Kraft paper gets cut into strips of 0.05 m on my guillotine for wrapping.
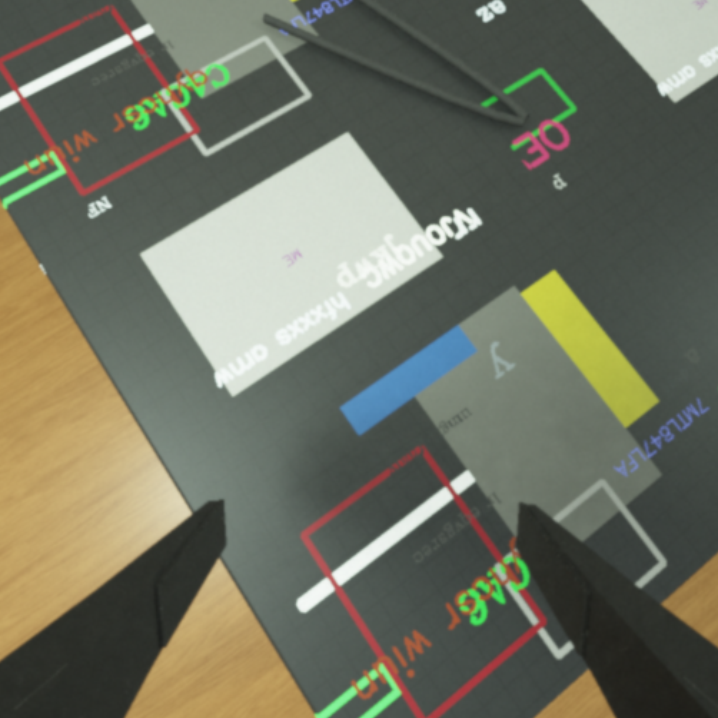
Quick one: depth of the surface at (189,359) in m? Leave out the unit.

0.14

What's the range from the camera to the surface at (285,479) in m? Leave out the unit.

0.135

